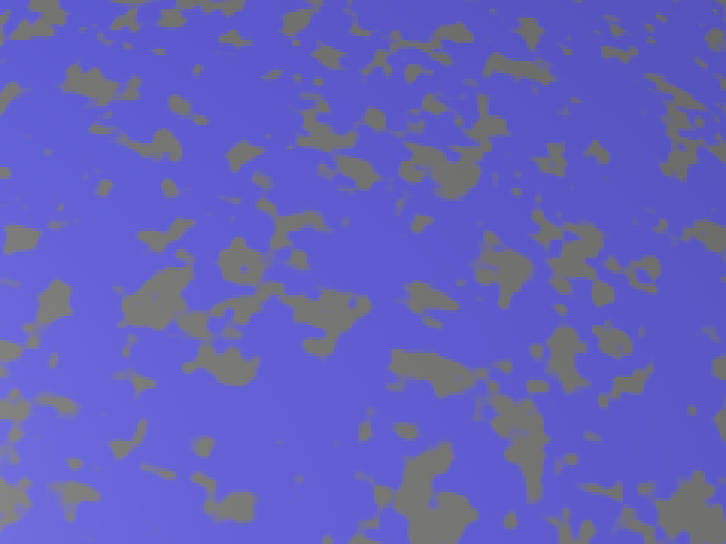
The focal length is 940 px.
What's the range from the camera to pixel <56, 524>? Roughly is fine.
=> Approximately 16cm.
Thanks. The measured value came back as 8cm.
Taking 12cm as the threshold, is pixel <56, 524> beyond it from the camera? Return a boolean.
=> false
